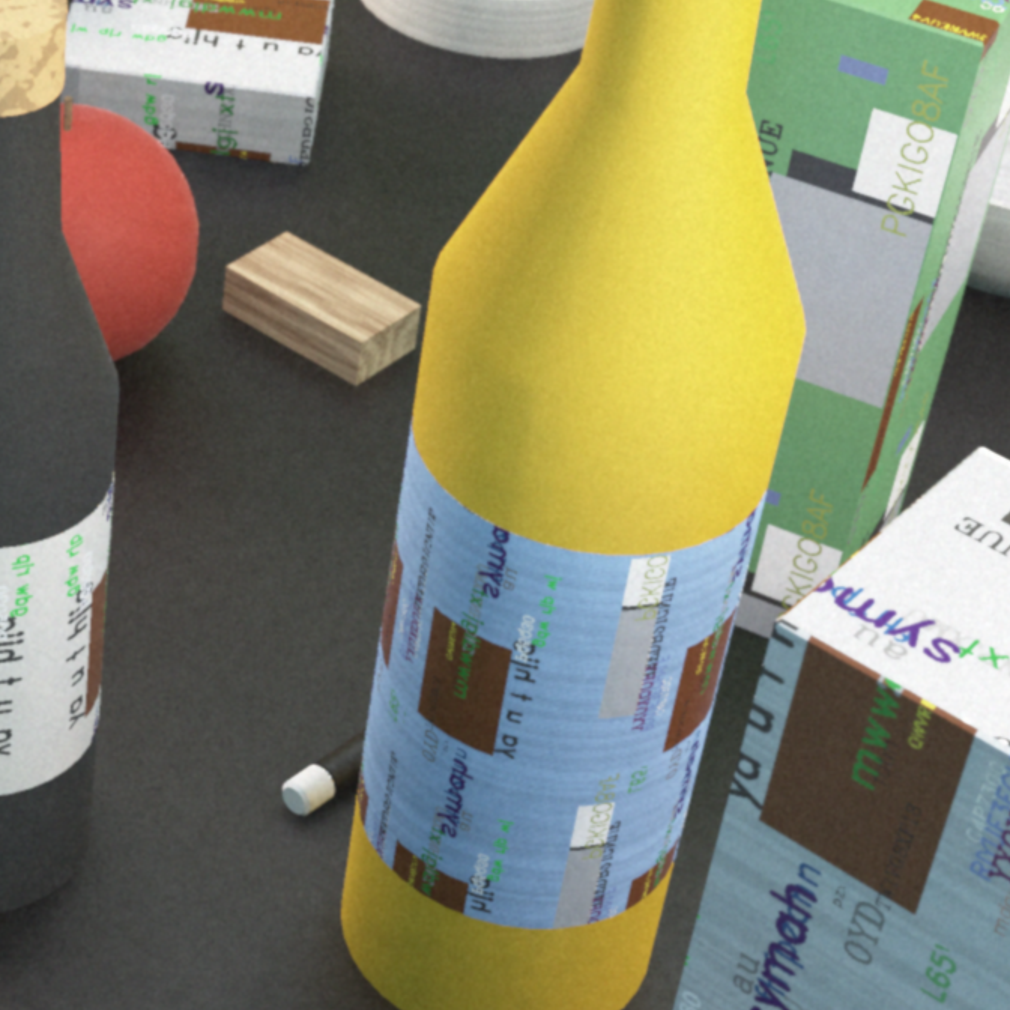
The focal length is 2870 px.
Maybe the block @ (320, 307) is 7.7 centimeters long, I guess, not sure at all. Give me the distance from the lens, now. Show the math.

Real size ≈ 5.9 cm
Endpoints: (236, 262), (403, 354)
Size in the image = √((403 − 236)² + (354 − 262)²) = 191 px
Depth = focal length × real size ÷ size in the image = 2870 × 5.9 ÷ 191 = 88.7 cm
